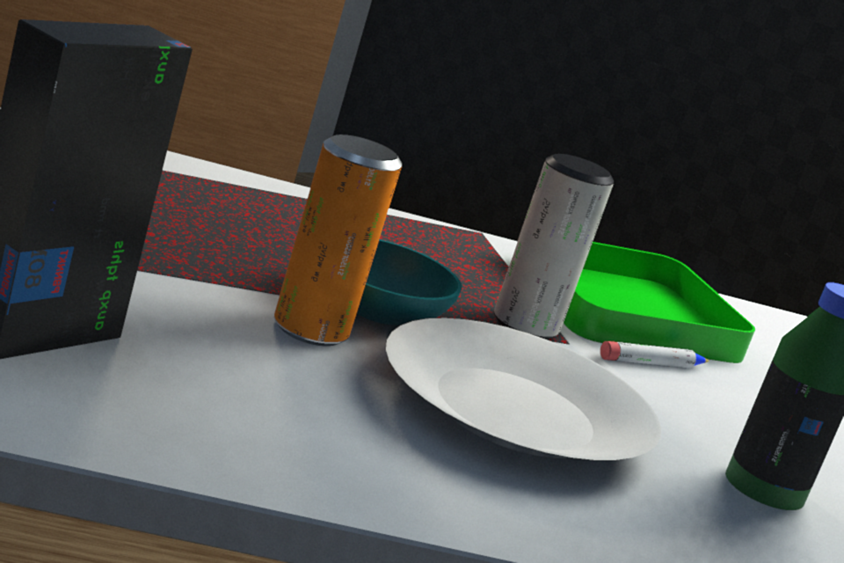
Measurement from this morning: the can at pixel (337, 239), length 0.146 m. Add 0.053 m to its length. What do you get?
0.199 m
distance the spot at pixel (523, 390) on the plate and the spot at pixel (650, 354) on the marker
0.17 m
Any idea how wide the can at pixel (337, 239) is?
0.055 m
